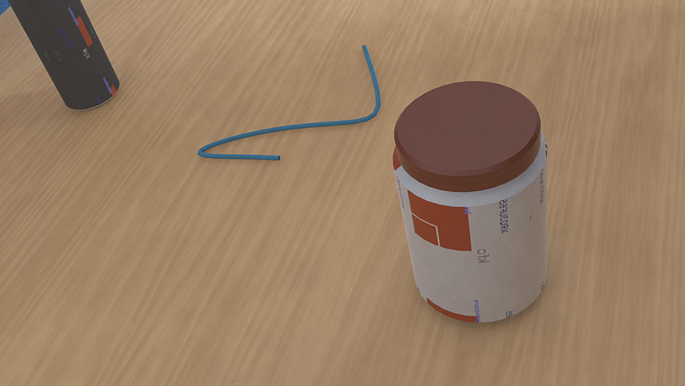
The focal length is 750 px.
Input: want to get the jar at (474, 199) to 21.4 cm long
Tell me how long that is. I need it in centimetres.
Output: 13.9
